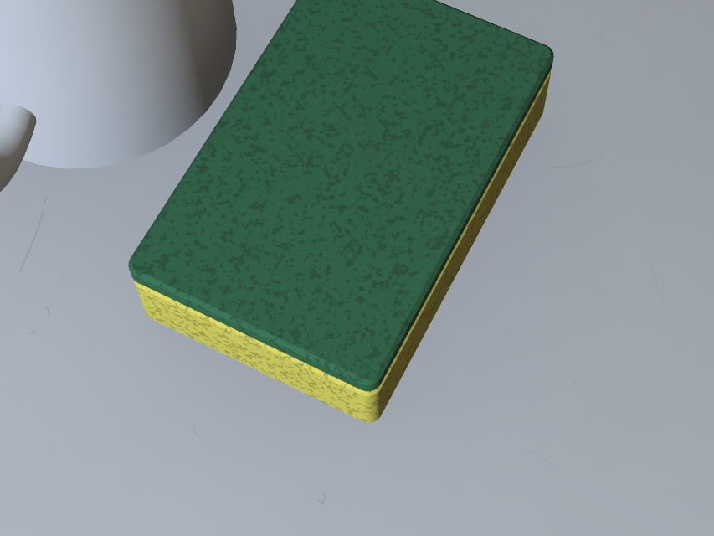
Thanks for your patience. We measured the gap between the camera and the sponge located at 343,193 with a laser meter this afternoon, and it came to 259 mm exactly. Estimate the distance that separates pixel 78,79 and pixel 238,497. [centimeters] 8.1
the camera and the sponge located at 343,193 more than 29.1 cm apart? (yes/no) No.
